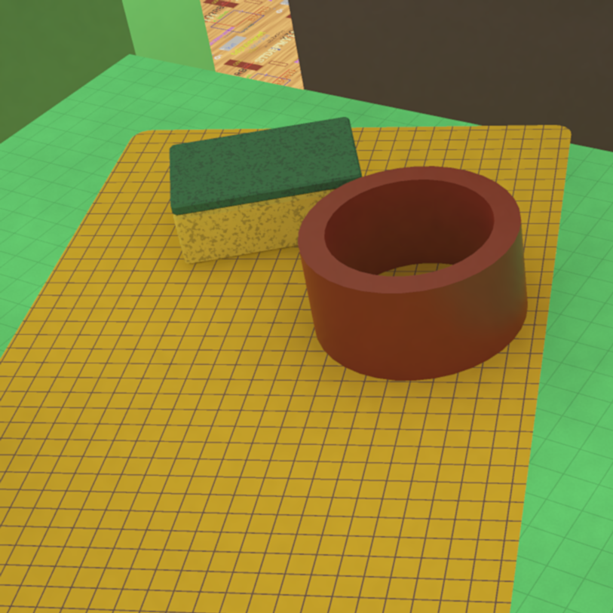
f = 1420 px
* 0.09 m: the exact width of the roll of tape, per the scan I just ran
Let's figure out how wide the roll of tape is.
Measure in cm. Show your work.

Physical size ≈ 9.0 cm (your figure)
So the width is 9.0 cm.
